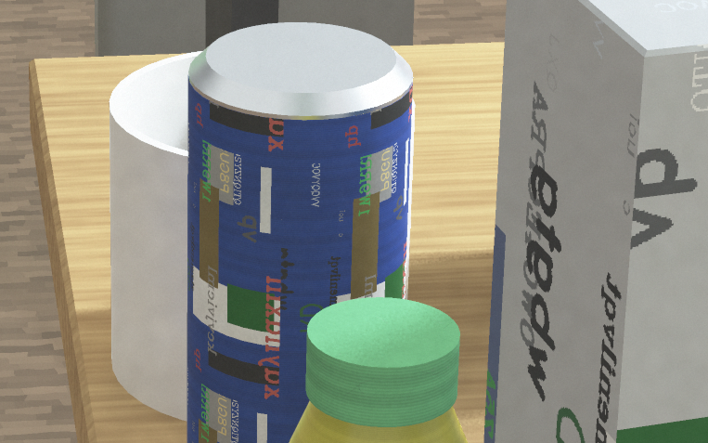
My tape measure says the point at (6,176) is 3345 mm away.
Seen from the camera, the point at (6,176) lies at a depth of 3345 mm.
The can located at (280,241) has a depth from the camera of 802 mm.
